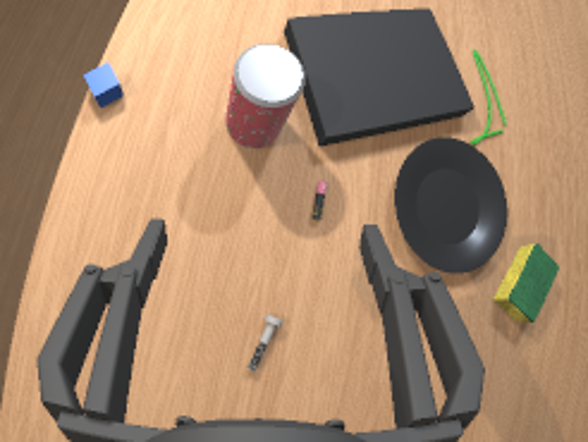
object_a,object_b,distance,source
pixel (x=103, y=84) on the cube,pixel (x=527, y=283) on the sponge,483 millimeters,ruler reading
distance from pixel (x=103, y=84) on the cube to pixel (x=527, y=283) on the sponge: 483 millimeters.
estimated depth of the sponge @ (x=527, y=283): 404 millimeters.
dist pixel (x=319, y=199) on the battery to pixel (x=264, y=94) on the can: 131 millimeters.
